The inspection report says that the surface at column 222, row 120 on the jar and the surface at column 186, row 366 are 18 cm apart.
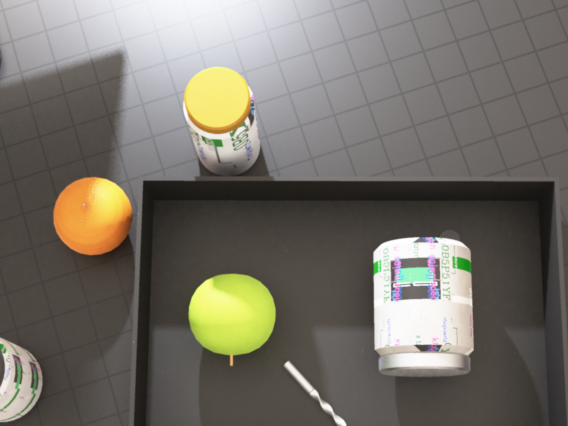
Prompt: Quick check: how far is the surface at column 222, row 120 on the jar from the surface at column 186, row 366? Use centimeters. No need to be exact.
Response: 18 cm, as you mentioned.

